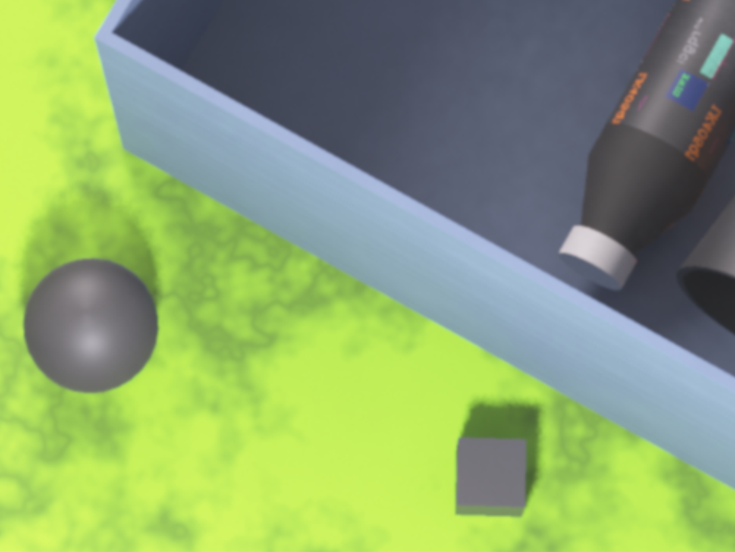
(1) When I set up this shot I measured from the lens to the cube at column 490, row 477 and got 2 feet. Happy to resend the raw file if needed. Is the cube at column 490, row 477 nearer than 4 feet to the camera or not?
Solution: Yes
